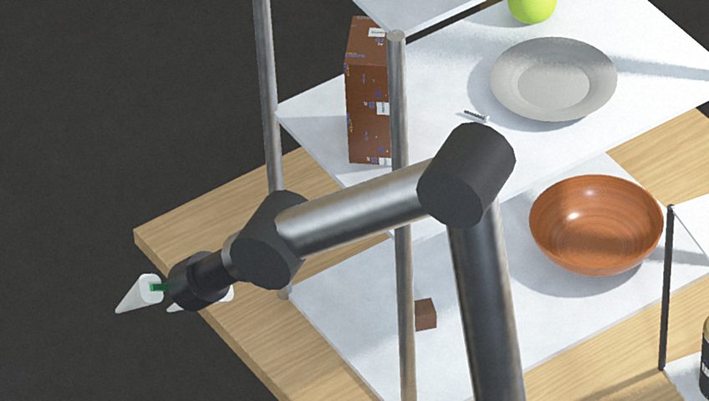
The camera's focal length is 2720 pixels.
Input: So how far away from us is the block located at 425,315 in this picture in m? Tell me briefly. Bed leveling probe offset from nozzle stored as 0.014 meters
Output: Somewhere near 3.47 meters.
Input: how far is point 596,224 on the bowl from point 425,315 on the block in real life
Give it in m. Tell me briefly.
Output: Around 0.29 meters.
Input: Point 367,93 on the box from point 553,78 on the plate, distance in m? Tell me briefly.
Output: approx 0.29 meters
